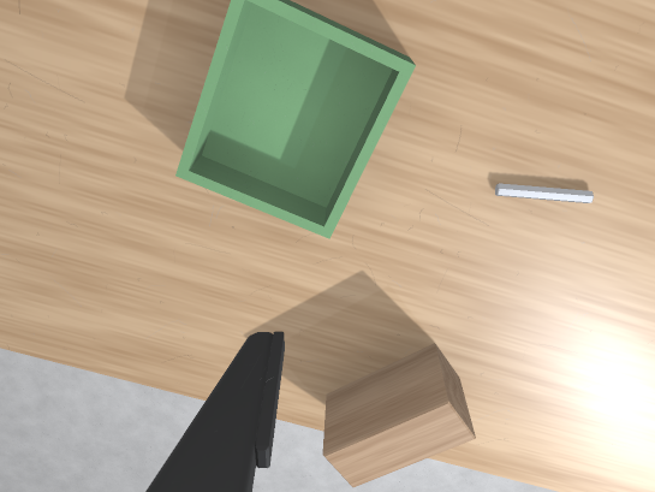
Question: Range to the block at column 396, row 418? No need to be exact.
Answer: 12 inches

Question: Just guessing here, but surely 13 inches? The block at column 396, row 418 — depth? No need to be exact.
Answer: 12 inches

